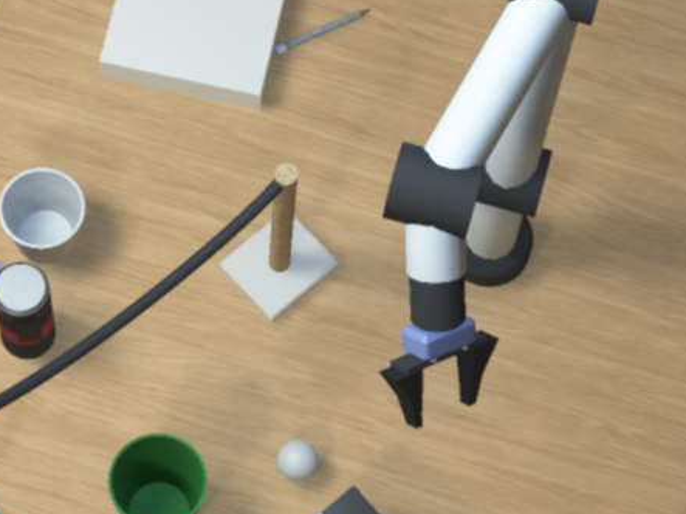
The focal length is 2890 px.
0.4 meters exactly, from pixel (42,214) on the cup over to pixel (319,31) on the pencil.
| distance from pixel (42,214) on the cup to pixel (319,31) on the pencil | 0.4 meters |
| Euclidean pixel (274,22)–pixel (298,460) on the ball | 0.54 meters |
